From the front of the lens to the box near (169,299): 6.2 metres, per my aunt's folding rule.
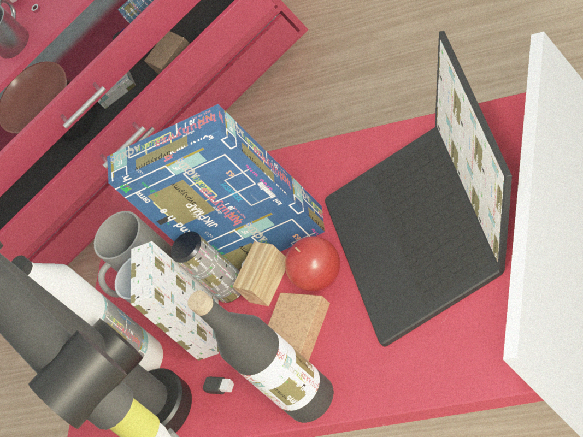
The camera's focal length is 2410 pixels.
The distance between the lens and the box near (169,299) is 6.2 metres.
